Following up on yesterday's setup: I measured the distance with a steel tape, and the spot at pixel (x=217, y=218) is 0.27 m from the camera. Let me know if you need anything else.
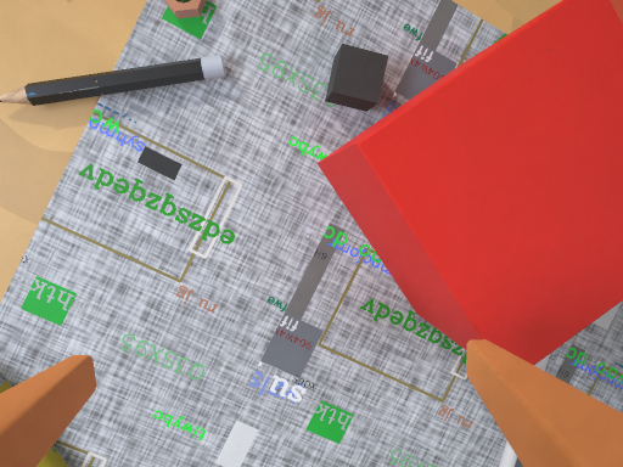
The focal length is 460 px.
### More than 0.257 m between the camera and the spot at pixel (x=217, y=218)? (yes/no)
yes

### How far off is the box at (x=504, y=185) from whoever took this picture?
around 0.175 m

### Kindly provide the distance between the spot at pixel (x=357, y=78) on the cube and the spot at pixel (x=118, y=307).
around 0.186 m

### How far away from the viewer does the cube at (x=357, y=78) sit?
around 0.247 m

